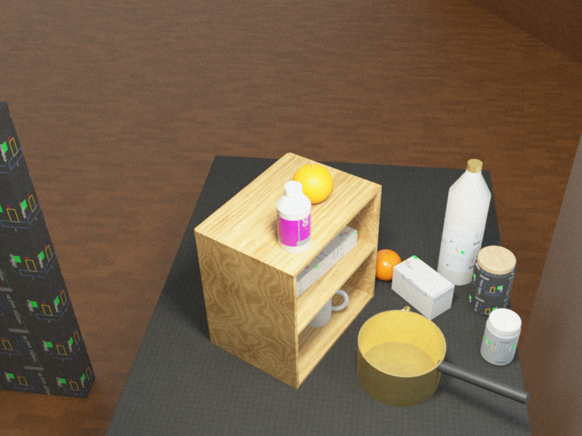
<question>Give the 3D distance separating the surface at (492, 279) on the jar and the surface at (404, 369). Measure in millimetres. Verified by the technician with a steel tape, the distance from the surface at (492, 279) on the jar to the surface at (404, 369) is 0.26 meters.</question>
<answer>260 millimetres</answer>
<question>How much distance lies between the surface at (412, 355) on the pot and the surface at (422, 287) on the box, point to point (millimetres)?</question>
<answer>149 millimetres</answer>
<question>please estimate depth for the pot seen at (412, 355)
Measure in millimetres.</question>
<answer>1398 millimetres</answer>
